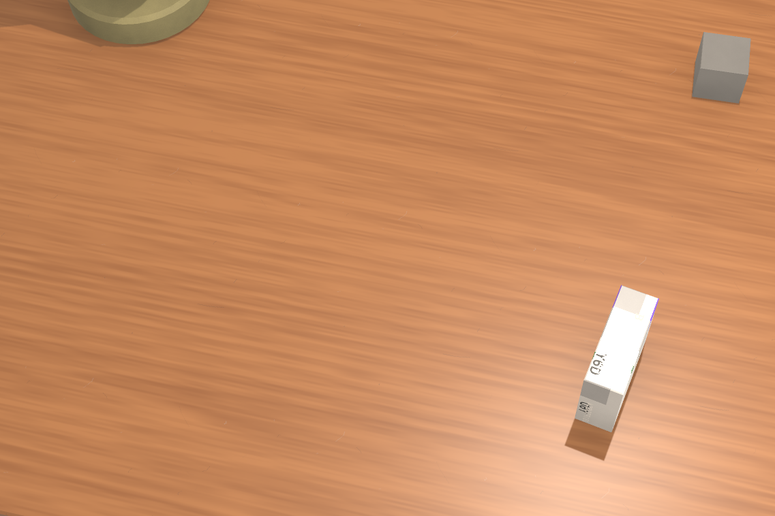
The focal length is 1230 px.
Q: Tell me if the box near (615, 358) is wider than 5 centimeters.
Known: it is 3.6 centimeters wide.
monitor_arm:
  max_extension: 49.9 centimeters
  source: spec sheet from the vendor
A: nope
